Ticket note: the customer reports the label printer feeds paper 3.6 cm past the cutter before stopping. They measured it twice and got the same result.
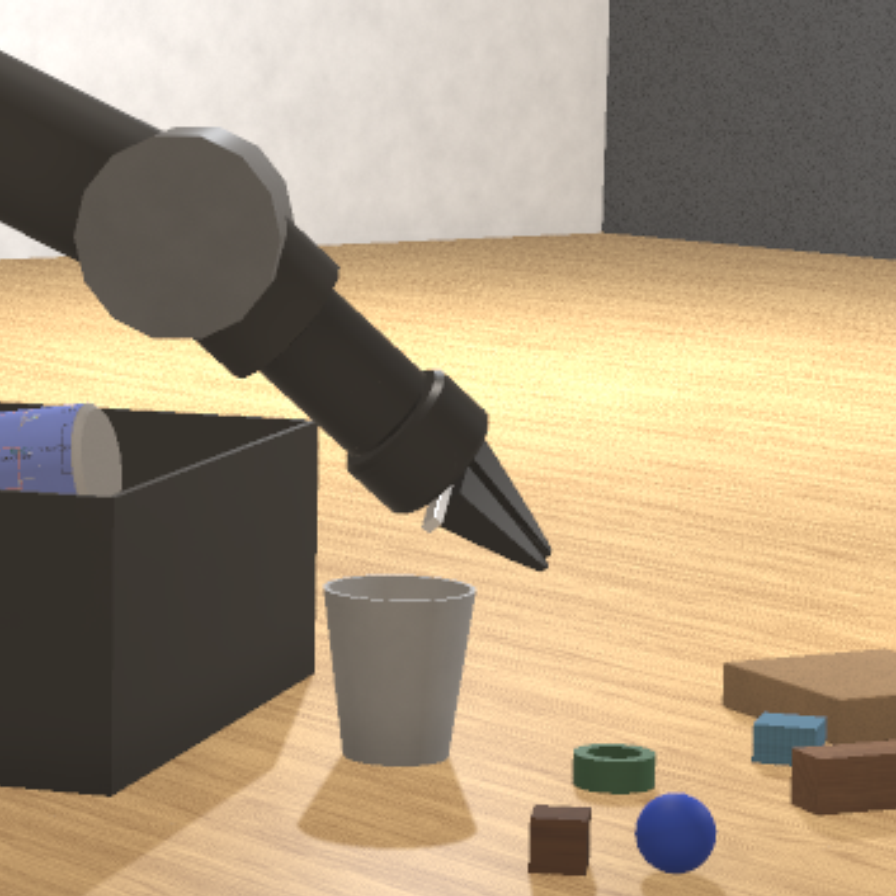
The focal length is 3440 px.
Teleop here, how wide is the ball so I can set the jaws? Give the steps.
Distance ≈ 177.3 cm
Opposite edges: (635, 832), (714, 832)
Span in the image = 714 - 635 = 79 px
Physical span = distance * span in the image / focal length = 177.3 * 79 / 3440 = 4.1 cm
